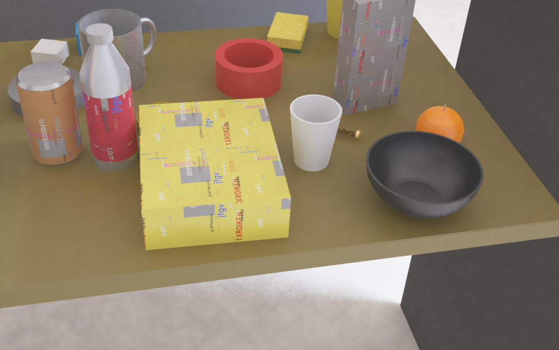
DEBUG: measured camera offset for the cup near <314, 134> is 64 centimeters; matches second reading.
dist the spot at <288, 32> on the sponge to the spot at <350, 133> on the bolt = 19.6 centimeters.
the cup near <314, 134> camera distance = 64 centimeters.
